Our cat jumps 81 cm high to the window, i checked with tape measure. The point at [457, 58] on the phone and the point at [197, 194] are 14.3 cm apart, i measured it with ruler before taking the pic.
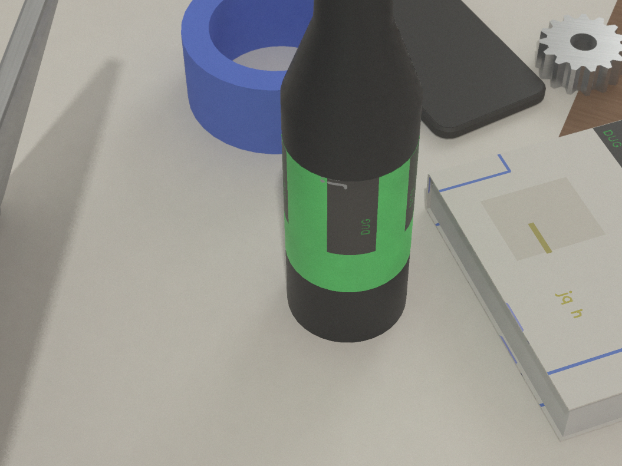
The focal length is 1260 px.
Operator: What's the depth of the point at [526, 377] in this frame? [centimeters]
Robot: 48
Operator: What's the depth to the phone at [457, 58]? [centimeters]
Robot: 59.1
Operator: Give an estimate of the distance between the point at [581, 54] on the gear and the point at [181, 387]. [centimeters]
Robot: 24.5
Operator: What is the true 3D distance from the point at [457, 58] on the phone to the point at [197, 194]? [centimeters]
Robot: 14.3
